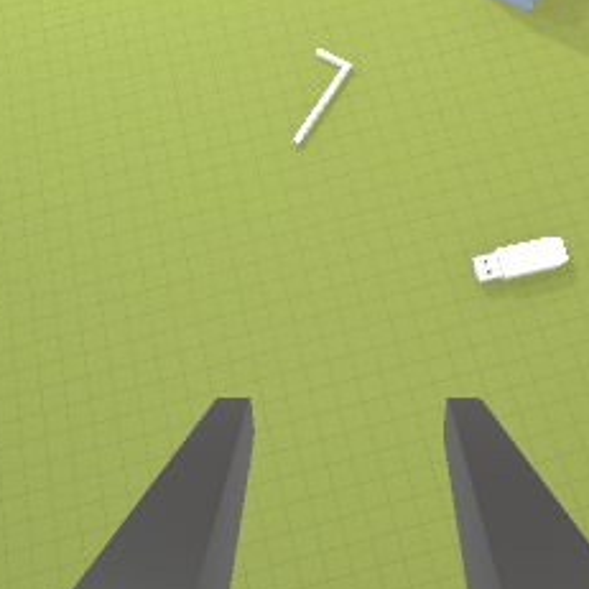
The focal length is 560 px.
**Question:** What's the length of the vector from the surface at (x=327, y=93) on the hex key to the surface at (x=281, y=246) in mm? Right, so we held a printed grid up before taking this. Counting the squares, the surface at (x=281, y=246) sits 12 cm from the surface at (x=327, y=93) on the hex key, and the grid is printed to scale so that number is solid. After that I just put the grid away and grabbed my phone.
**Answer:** You said it's 120 mm.

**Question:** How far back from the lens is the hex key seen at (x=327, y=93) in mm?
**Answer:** The depth is 402 mm.

